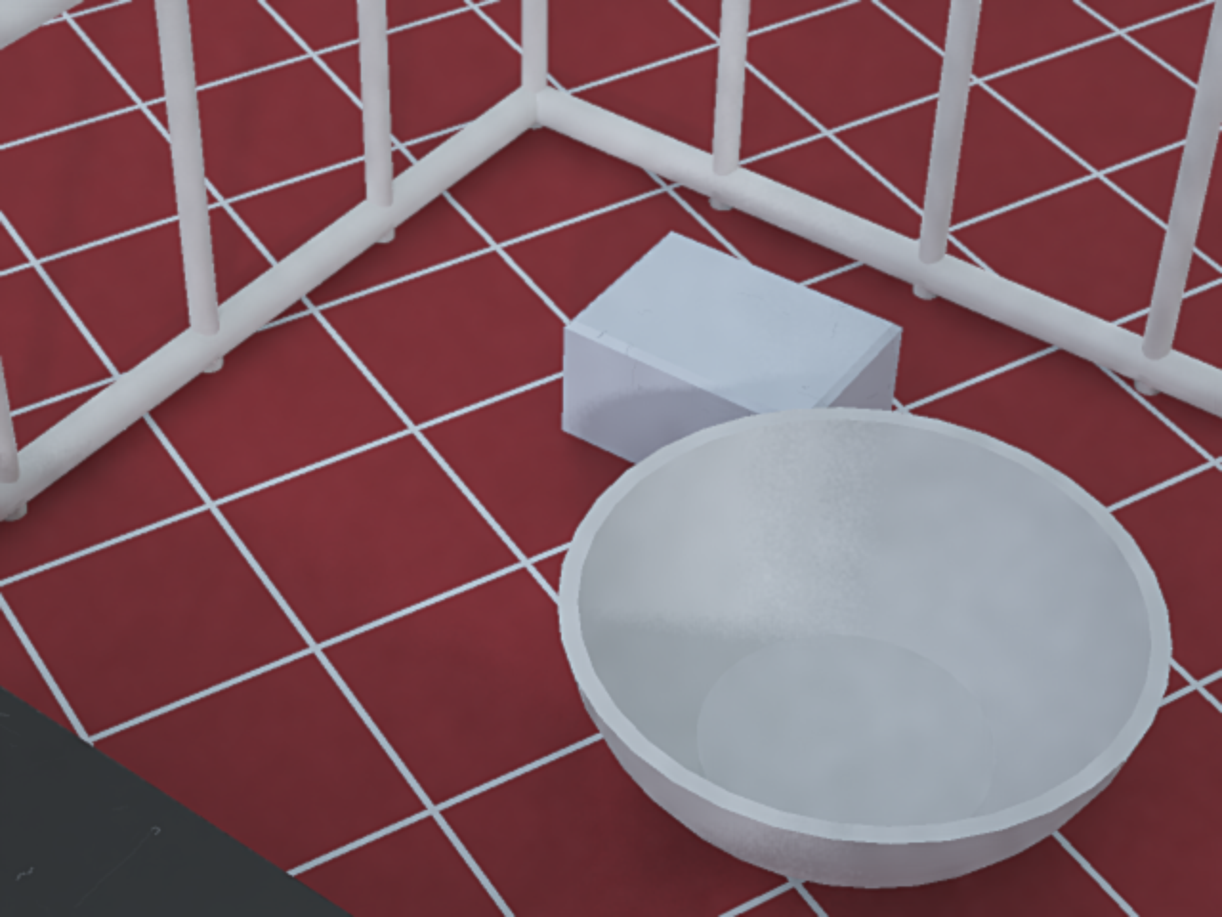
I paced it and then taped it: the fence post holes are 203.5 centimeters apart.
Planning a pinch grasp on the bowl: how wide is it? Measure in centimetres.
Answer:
9 centimeters
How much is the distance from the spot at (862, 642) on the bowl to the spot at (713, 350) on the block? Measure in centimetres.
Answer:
5.8 centimeters
